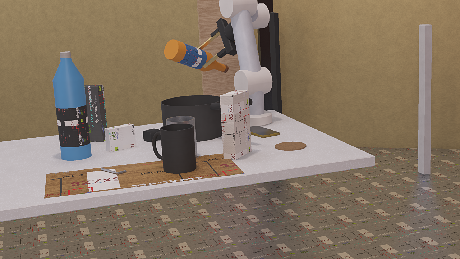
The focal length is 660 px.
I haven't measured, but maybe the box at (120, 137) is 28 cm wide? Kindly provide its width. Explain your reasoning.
Depth ≈ 201.6 cm
Edges: (105, 140), (135, 135)
Size in the image = √((135 - 105)² + (140 - 135)²) = 30 px
Real size = depth · size in the image / focal length = 201.6 · 30 / 660 = 9.2 cm
